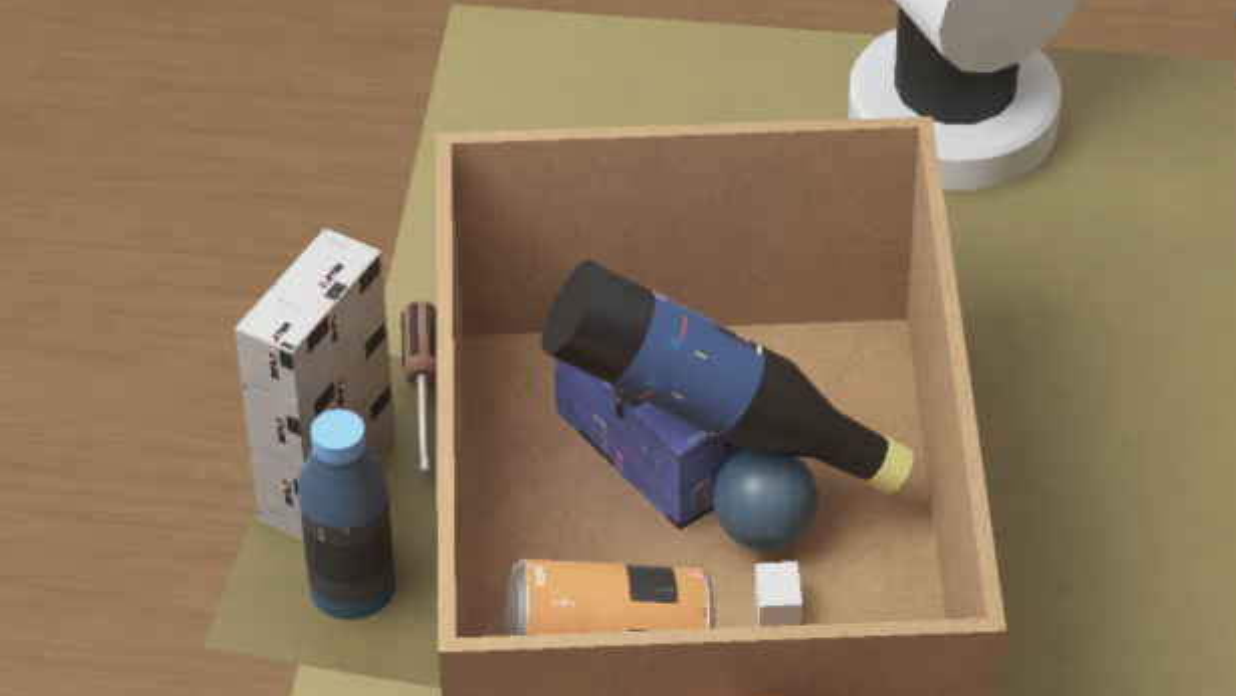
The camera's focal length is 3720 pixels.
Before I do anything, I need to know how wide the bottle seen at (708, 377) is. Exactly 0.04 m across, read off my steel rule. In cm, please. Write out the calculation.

Real size ≈ 4.0 cm, as given
Answer: 4.0 cm
